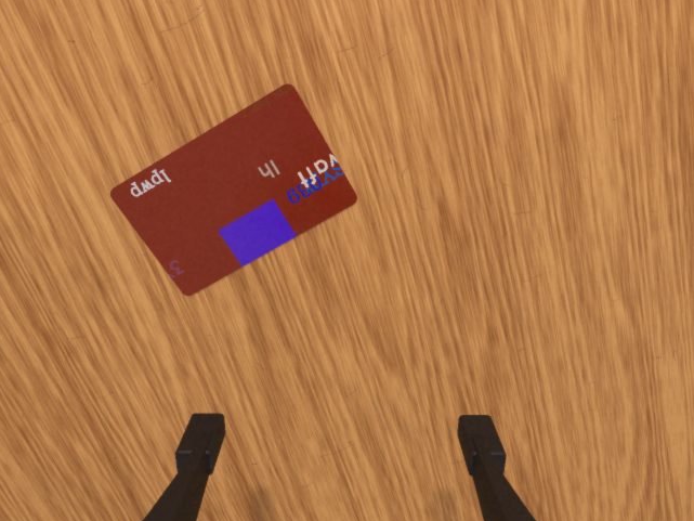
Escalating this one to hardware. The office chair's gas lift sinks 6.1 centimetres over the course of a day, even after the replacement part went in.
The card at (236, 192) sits 21.7 centimetres from the camera.
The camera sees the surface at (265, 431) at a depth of 25.8 centimetres.
